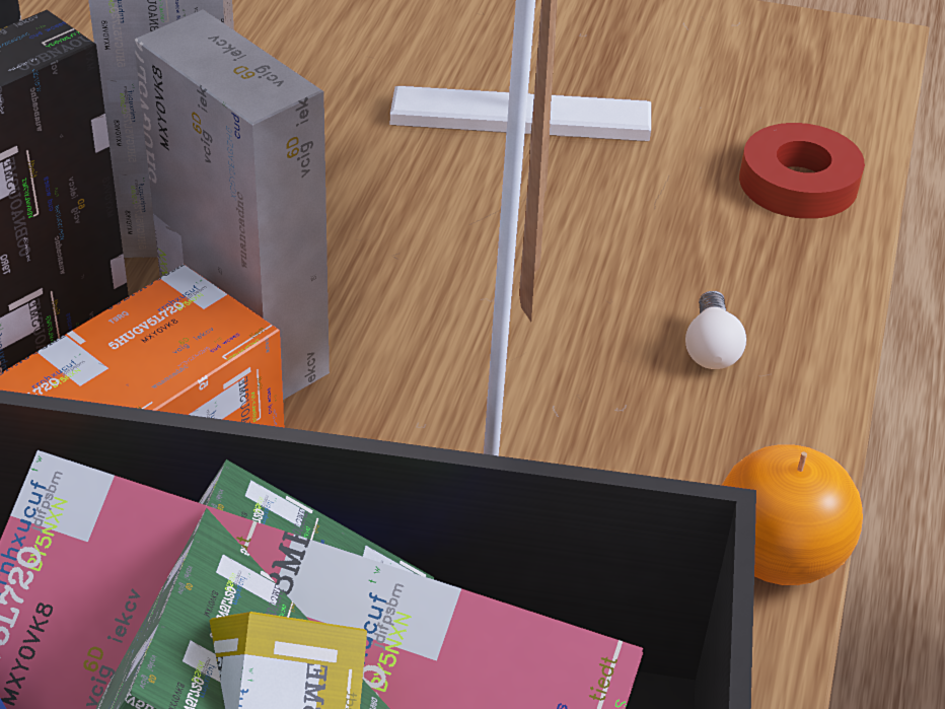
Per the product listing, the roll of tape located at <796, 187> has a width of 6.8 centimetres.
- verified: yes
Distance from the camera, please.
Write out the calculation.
Physical span ≈ 6.8 cm (from the question)
Opposite edges: (742, 158), (860, 182)
Span in pixels = √((860 − 742)² + (182 − 158)²) = 120 px
Focal length ≈ 1680 px
Distance from the camera = focal length × physical span / span in pixels = 1680 × 6.8 / 120 = 95.2 cm
